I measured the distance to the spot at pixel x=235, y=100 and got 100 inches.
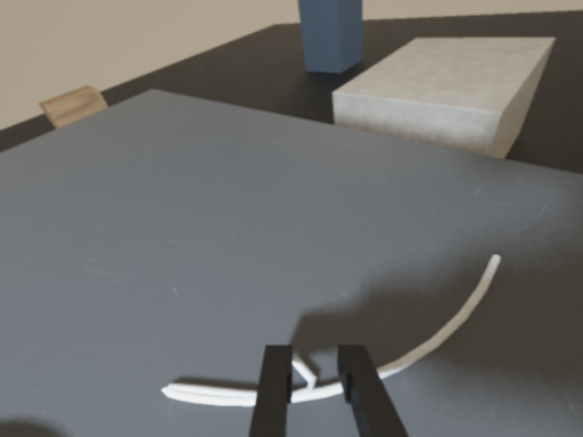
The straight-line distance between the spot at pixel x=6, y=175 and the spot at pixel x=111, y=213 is 9.1 inches.
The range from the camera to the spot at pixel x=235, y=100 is 100 inches.
